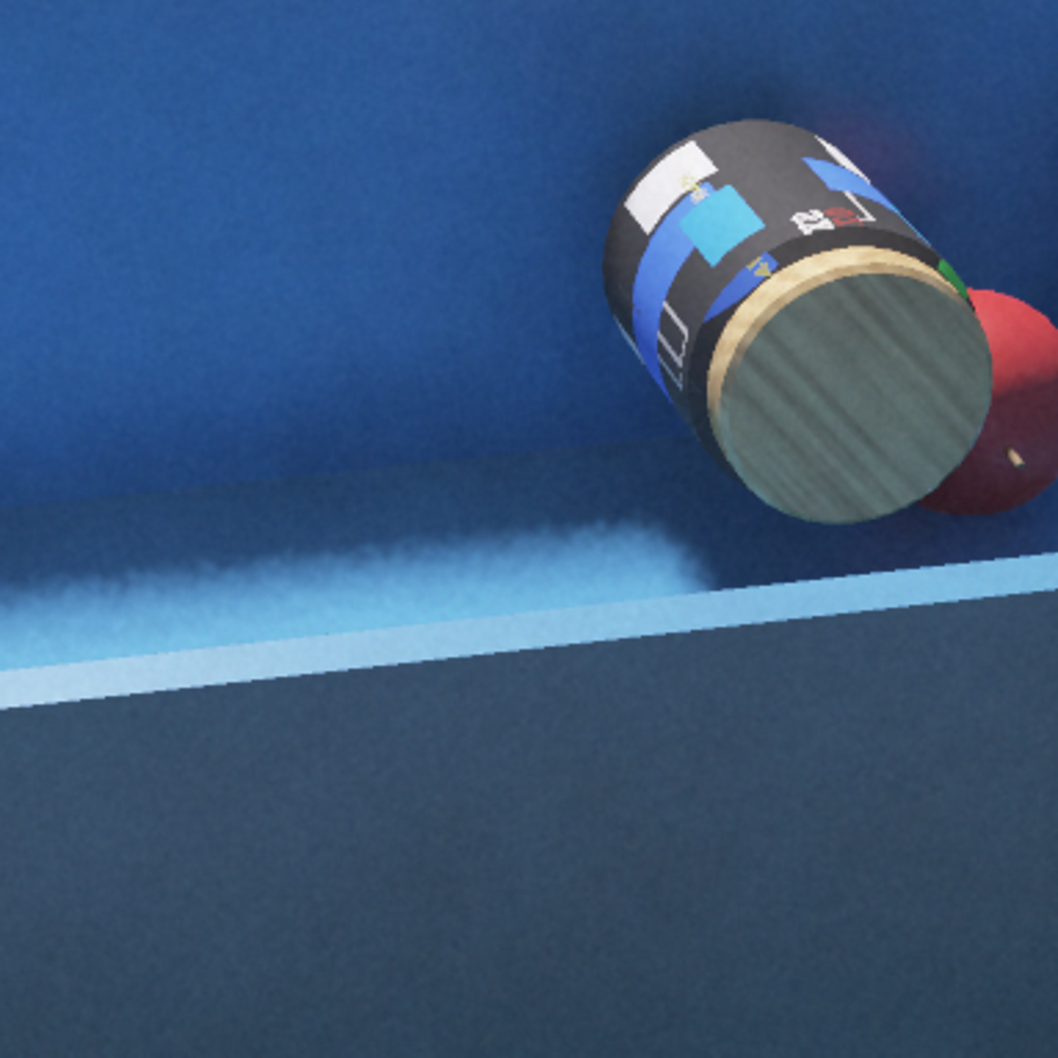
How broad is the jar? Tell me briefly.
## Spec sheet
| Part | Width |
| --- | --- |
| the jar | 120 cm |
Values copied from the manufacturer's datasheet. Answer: It looks closer to 7.9 cm, so I'd double-check that 120 cm.
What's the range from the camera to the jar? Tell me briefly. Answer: Depth: 101.3 cm.
